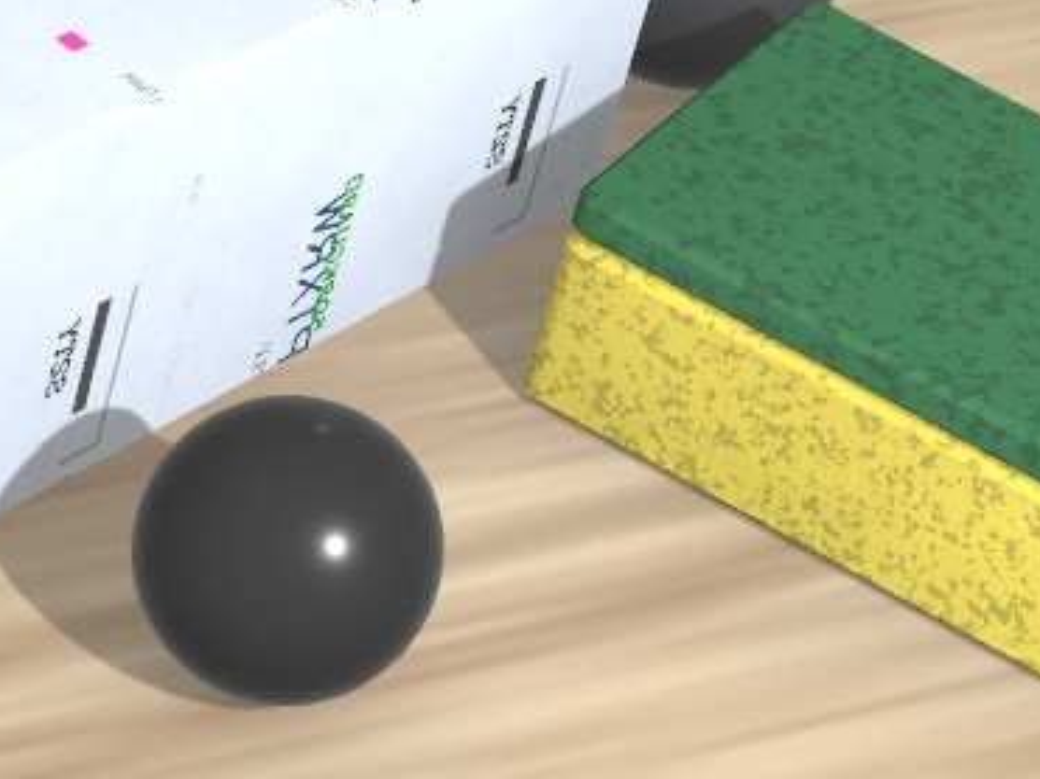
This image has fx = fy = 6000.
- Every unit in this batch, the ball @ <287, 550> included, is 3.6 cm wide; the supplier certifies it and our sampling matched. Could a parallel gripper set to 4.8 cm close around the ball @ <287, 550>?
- yes
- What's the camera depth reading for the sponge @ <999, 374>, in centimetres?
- around 76.2 cm
